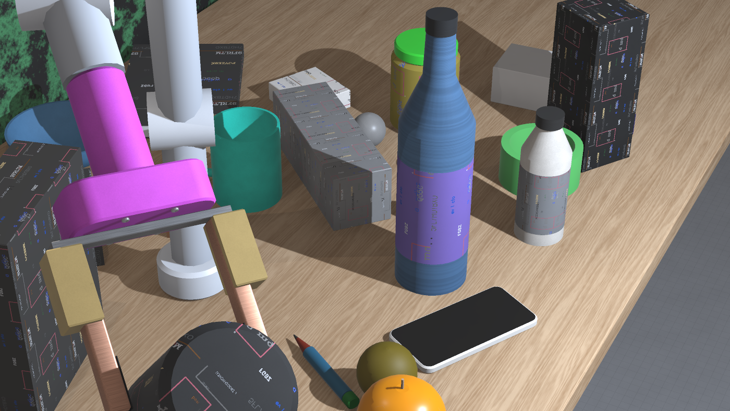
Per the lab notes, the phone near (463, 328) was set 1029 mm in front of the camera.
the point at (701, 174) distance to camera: 1235 mm
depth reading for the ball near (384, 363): 939 mm
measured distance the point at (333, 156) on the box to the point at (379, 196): 55 mm
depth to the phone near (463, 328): 1029 mm
